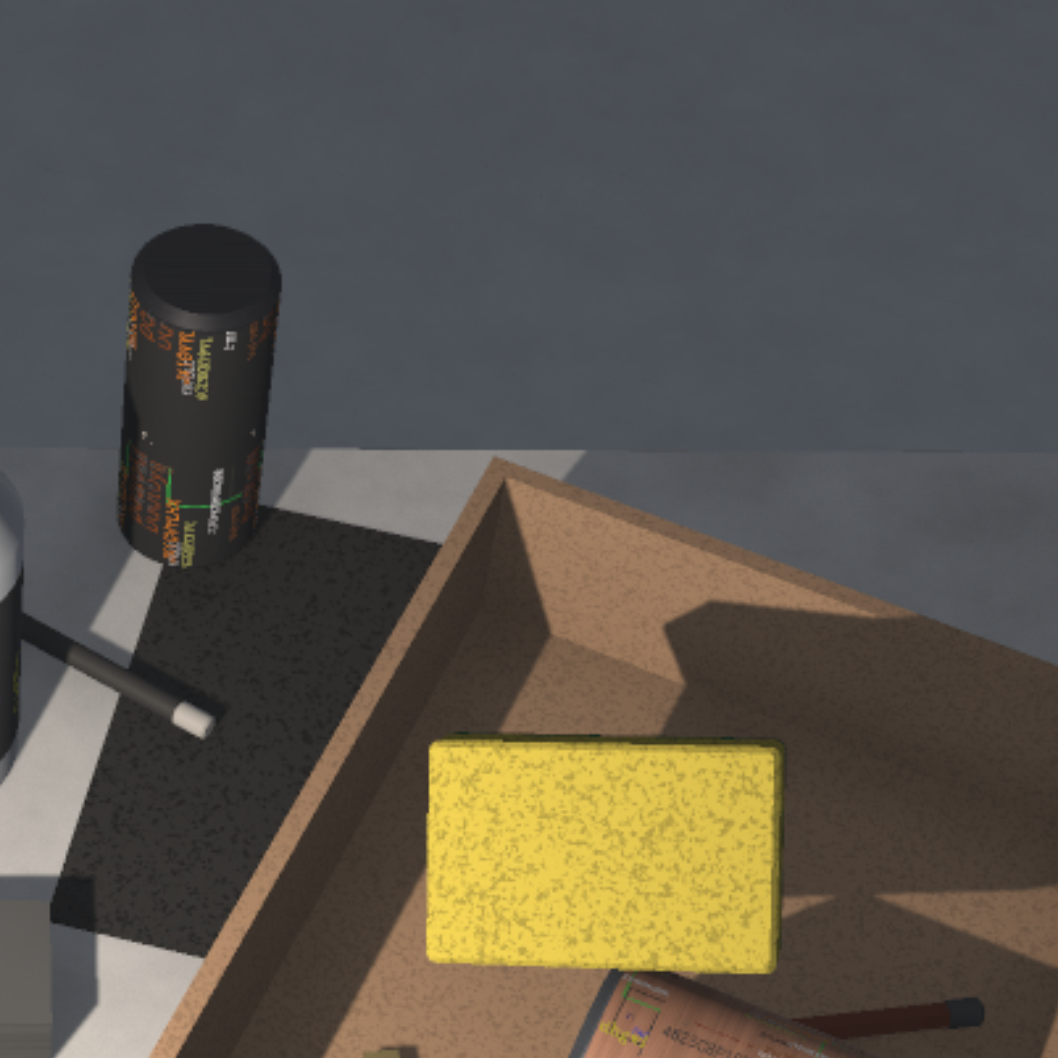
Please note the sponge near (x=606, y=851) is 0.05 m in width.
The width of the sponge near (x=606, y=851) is 0.05 m.
